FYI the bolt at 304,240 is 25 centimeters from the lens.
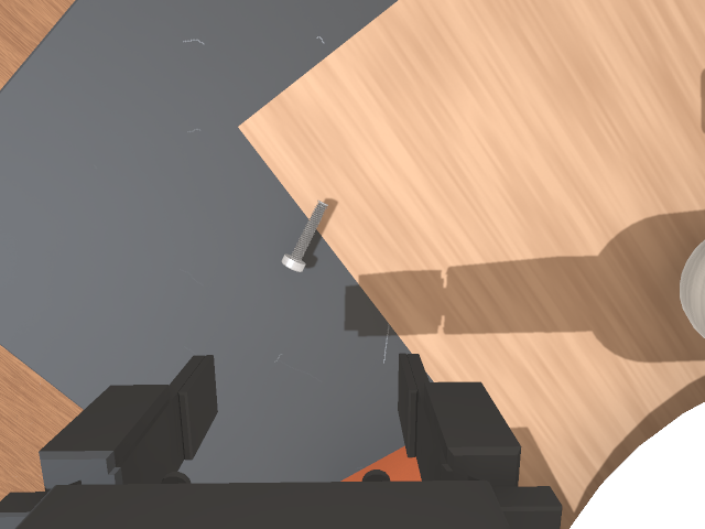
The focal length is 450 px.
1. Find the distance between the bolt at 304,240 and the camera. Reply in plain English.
The distance between the lens and the bolt at 304,240 is 25 centimeters.
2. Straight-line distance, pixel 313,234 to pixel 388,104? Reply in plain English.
In the real scene, pixel 313,234 and pixel 388,104 are separated by 8.2 centimeters, point to point.
